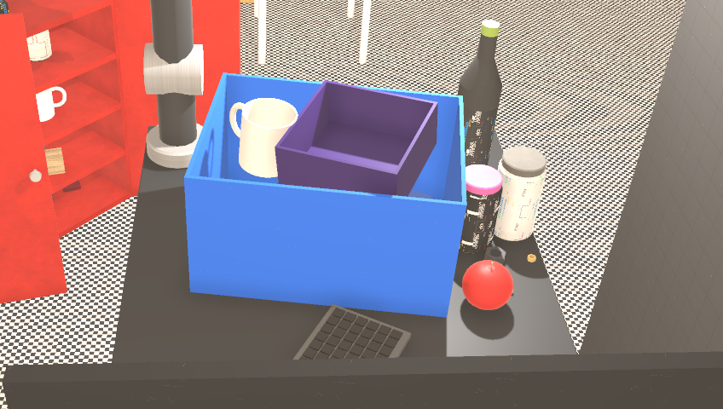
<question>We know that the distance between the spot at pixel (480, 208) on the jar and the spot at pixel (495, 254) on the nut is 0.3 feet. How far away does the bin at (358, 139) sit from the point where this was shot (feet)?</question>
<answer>4.4 feet</answer>
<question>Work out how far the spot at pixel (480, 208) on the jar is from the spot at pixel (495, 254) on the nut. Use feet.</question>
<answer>0.3 feet</answer>
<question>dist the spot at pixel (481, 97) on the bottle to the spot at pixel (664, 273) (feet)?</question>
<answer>1.6 feet</answer>
